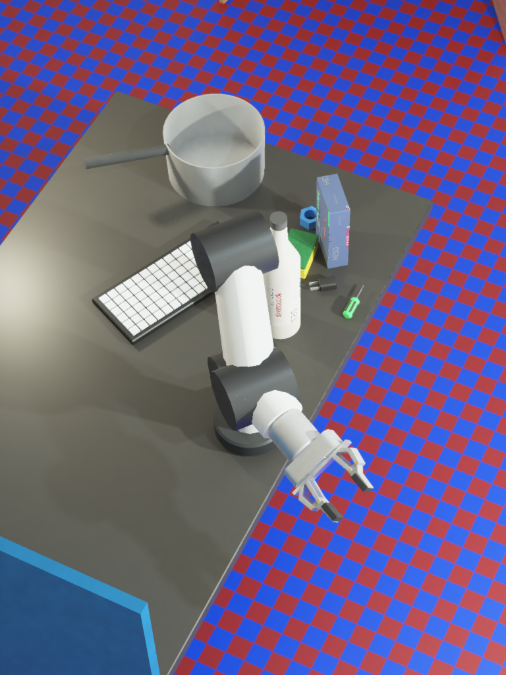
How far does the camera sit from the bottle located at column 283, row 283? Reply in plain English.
The bottle located at column 283, row 283 sits about 9 ft away.

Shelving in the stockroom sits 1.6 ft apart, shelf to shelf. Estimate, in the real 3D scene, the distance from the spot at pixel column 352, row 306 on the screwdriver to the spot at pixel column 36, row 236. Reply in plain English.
Somewhere around 2.1 ft.

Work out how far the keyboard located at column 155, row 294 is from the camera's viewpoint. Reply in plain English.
9.6 ft.

